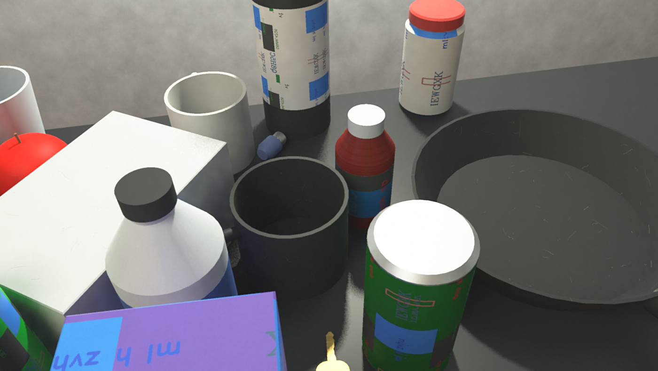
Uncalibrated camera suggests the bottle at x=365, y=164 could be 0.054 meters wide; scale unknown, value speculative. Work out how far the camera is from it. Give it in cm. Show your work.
Actual size ≈ 4.9 cm
Endpoints: (335, 166), (393, 166)
Size in the image = 393 - 335 = 58 px
Focal length ≈ 510 px
Distance from the camera = focal length * actual size / size in the image = 510 * 4.9 / 58 = 43.1 cm
